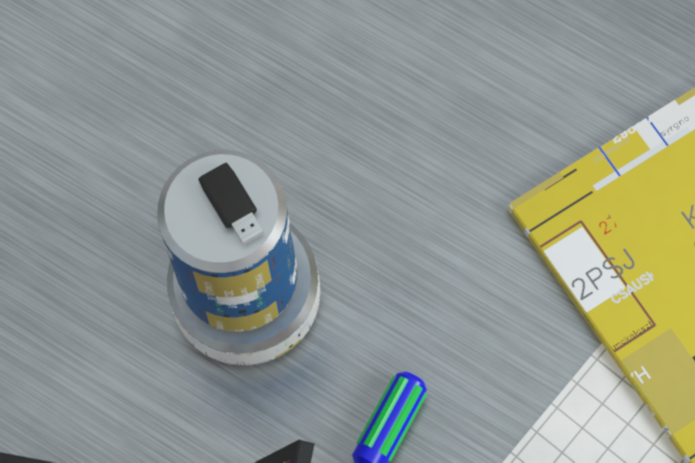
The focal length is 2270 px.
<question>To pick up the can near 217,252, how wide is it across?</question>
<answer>63 millimeters</answer>
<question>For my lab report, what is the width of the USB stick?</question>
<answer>18 millimeters</answer>
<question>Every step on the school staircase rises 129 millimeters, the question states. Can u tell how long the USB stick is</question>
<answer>42 millimeters</answer>
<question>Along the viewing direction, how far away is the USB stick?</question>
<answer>1147 millimeters</answer>
